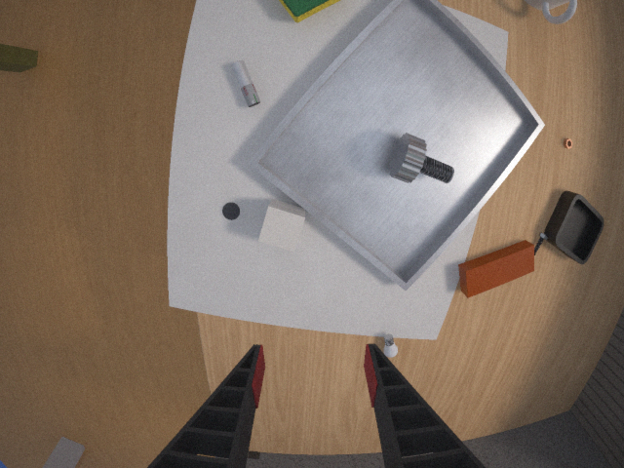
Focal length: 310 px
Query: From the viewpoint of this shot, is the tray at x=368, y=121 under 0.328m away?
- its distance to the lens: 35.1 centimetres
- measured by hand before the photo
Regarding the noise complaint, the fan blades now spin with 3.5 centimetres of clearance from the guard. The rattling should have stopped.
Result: No
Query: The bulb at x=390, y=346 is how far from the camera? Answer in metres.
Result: ~0.432m
